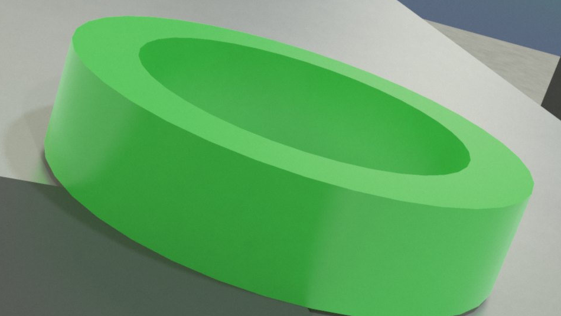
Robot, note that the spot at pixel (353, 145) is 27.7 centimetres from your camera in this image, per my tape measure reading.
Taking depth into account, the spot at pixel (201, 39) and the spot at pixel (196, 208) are 7.7 centimetres apart.
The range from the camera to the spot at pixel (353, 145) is 27.7 centimetres.
